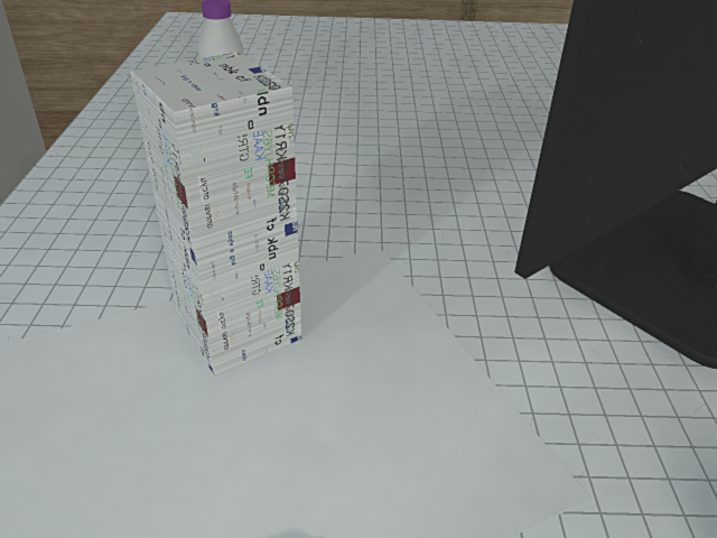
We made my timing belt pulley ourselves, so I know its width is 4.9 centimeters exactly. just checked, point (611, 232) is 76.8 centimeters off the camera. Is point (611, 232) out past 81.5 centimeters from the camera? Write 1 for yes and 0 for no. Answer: 0
